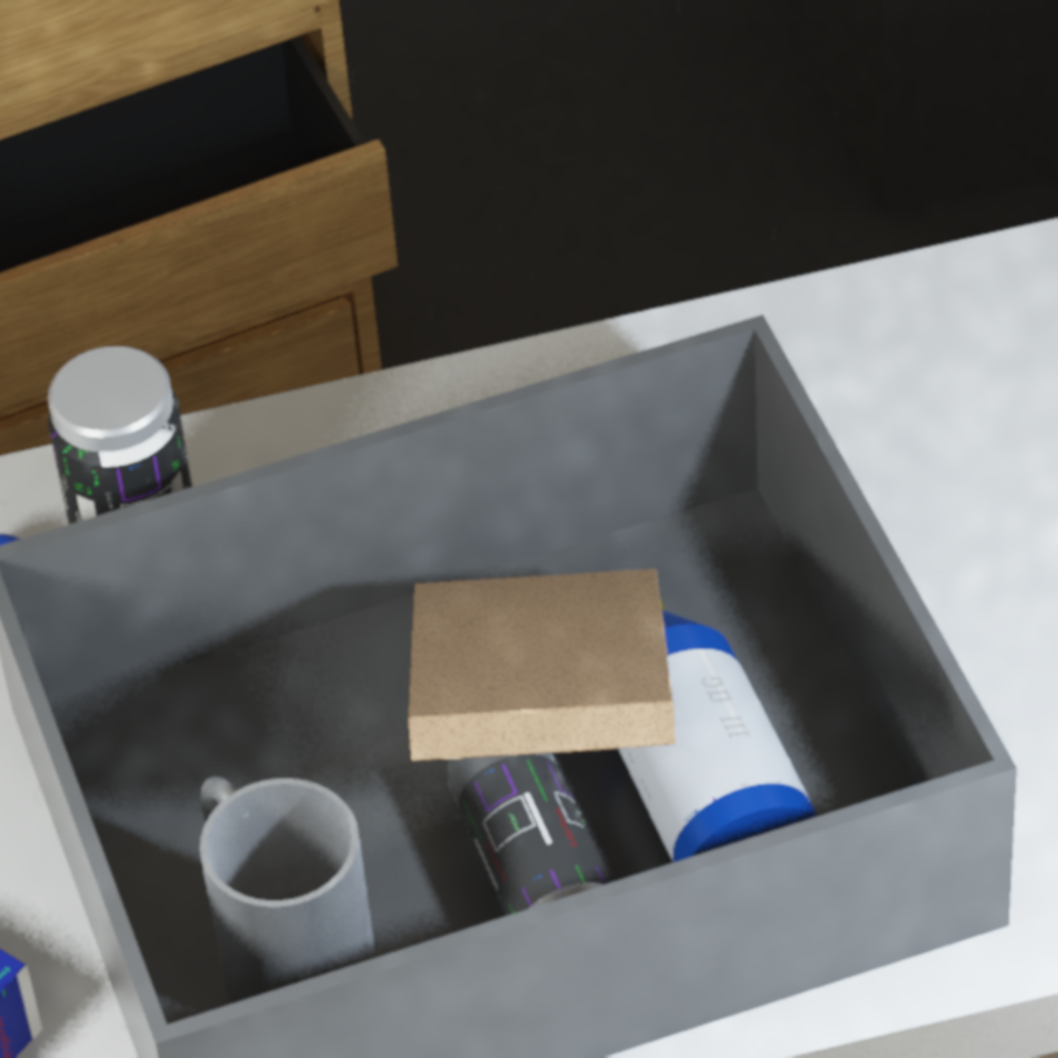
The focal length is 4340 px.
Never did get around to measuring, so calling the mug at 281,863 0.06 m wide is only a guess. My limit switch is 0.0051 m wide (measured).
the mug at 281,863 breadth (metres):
0.07
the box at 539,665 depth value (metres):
1.96
